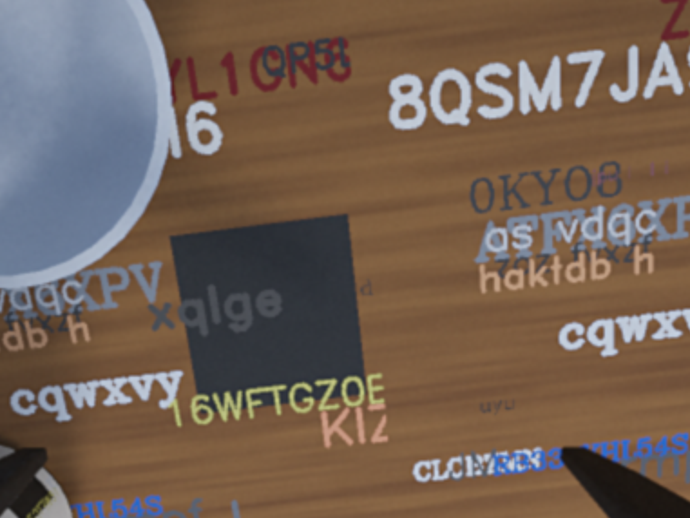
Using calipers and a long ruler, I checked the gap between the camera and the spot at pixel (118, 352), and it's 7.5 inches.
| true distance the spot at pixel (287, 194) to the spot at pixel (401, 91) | 1.9 inches |
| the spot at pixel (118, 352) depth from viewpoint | 7.5 inches |
